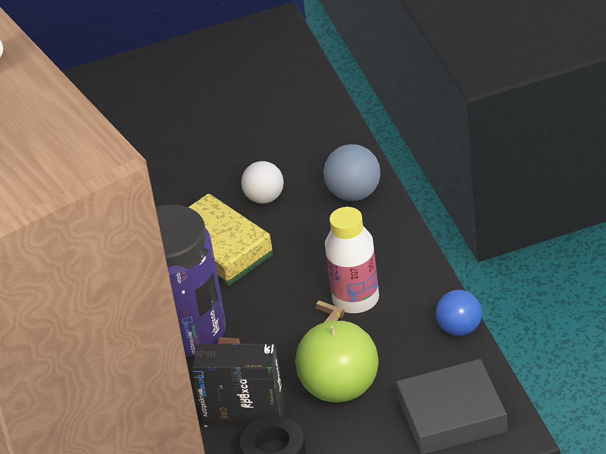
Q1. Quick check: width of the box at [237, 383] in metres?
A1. Close to 0.08 meters.

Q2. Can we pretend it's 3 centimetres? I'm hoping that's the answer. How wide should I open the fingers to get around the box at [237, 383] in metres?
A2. About 0.08 meters across.

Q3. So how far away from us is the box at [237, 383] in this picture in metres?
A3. It's about 2 meters away.

